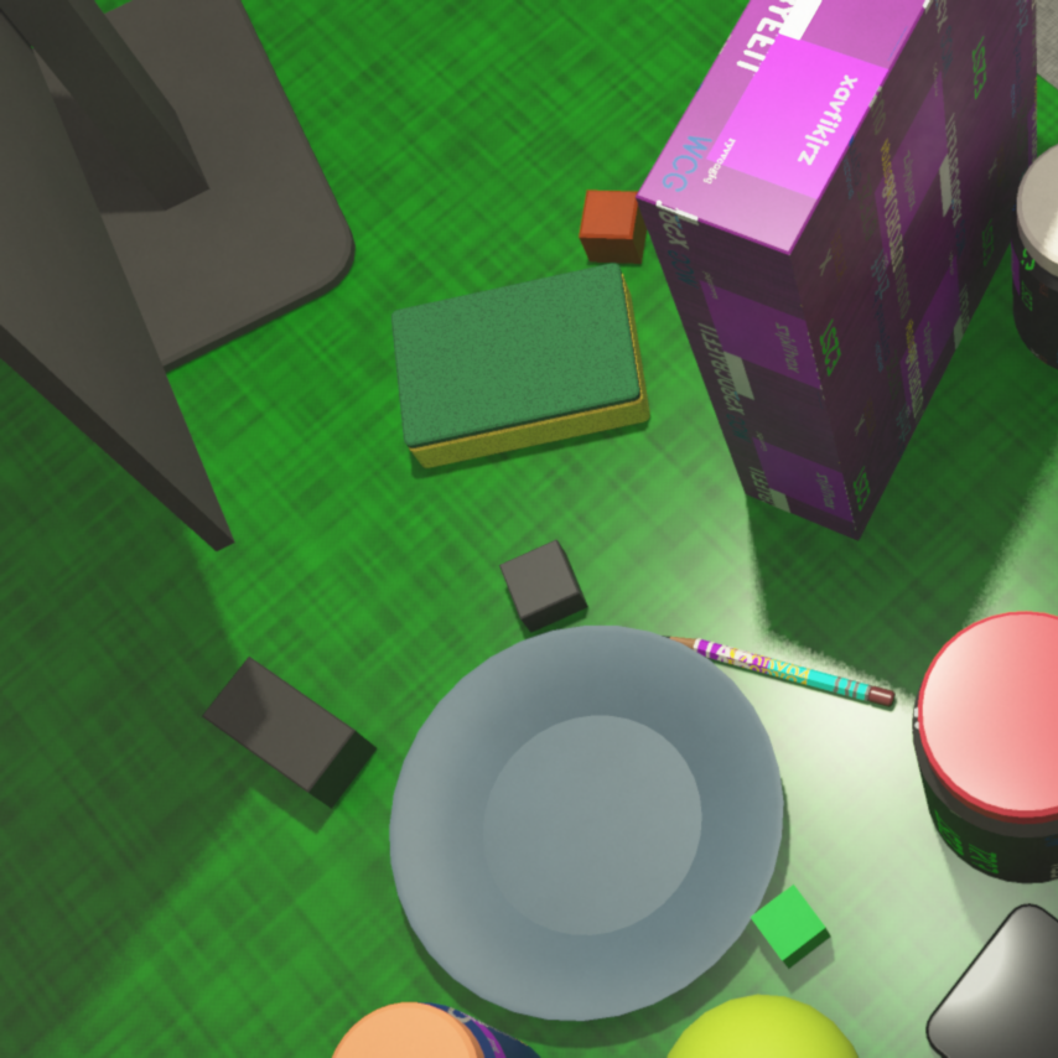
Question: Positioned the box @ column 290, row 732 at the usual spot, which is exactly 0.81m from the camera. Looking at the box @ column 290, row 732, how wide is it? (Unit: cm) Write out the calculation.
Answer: Distance from the camera = 81.0 cm (as stated)
Endpoints: (267, 762), (312, 700)
Size in pixels = √((312 - 267)² + (762 - 700)²) = 77 px
Focal length ≈ 1870 px
Real size = distance from the camera · size in pixels / focal length = 81.0 · 77 / 1870 = 3.3 cm
